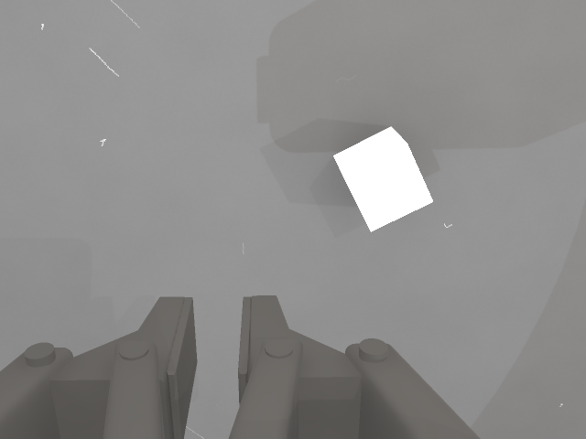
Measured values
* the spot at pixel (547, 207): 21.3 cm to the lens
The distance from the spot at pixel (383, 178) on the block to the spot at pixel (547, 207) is 7.1 cm.
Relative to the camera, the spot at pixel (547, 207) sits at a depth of 21.3 cm.
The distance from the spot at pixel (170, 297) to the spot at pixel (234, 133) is 10.1 cm.
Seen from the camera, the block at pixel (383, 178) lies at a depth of 18.1 cm.
